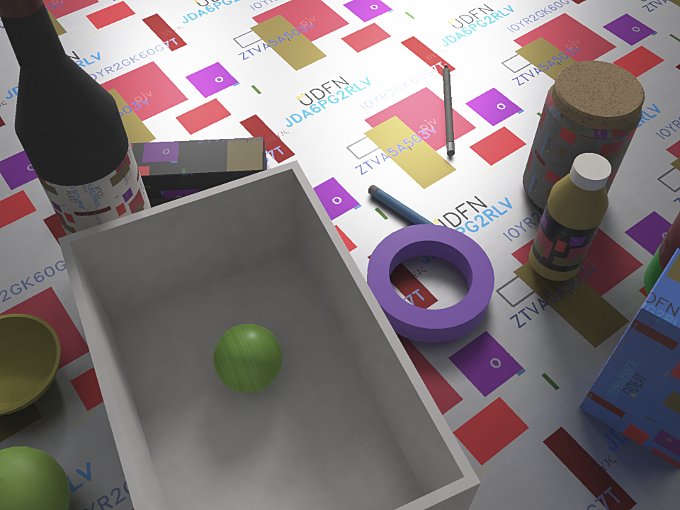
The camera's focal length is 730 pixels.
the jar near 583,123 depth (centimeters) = 63
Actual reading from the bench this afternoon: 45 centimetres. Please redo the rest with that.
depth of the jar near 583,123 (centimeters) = 45
